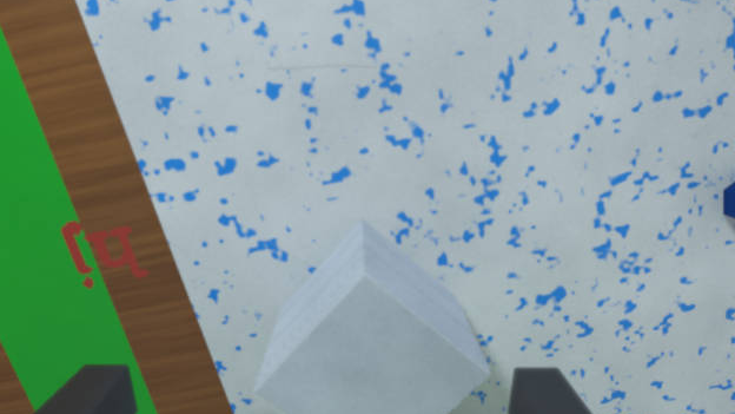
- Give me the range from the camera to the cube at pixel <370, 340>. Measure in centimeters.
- Around 9 centimetres.
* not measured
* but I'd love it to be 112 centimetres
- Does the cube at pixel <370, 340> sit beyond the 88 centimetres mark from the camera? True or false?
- False.
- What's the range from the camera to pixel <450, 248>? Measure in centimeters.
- Around 13 centimetres.
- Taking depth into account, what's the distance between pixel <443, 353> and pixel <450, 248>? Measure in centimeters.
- Around 4 centimetres.
